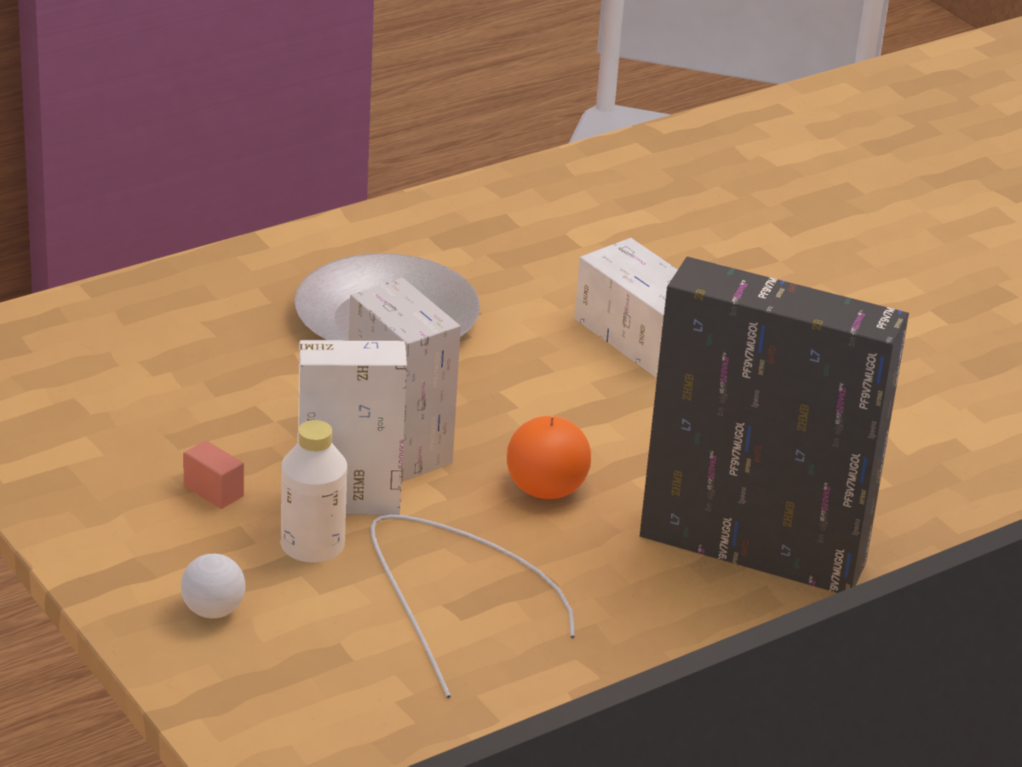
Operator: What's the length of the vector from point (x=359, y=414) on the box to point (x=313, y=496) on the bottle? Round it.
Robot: Straight line: 9 cm.
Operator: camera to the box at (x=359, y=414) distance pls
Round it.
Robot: It's roughly 245 cm from the lens.
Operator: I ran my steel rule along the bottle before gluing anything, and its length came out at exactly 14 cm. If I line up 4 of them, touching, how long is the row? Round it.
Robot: It works out to 56 cm.
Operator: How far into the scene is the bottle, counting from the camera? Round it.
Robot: Depth: 249 cm.
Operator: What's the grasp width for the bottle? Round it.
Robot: 6 cm
